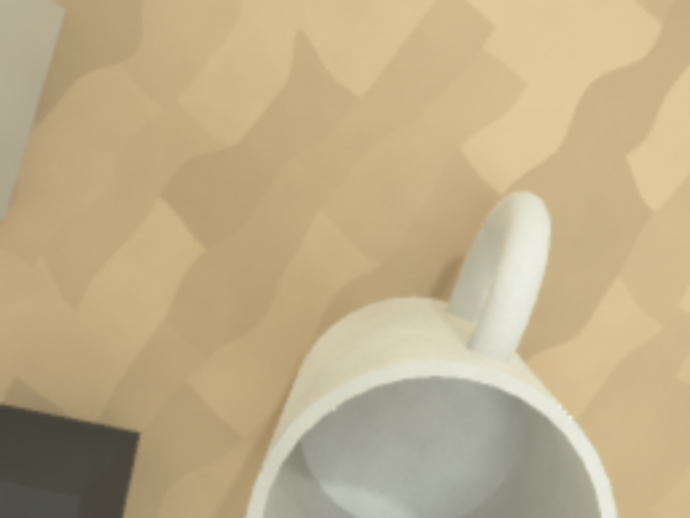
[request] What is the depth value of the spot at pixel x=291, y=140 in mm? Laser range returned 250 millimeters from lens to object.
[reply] 250 millimeters
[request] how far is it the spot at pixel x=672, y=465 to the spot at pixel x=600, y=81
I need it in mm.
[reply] About 121 millimeters
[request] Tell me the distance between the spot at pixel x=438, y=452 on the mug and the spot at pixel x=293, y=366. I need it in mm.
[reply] About 51 millimeters
